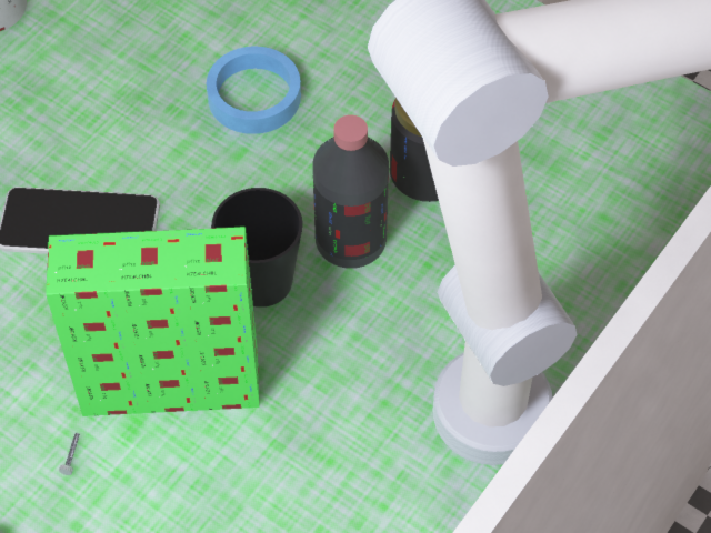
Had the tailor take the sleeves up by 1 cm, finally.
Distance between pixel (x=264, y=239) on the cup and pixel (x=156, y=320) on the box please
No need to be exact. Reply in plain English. About 23 cm.
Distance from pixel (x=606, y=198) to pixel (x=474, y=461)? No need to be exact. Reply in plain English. 32 cm or so.
